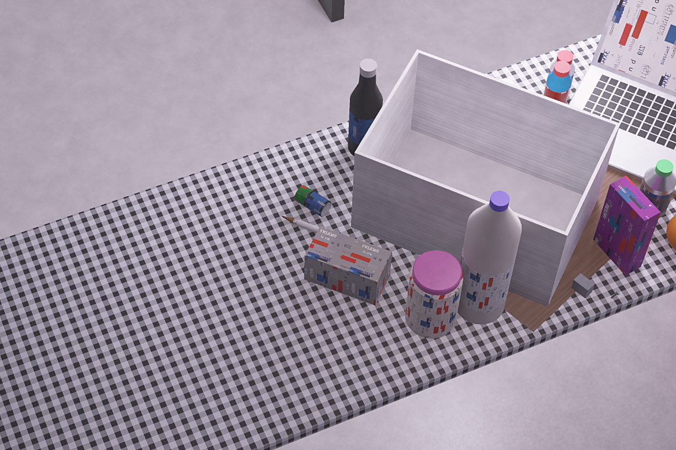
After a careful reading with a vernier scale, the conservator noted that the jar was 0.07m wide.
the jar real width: 0.07m
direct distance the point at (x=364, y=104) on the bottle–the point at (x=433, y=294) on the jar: 0.33m
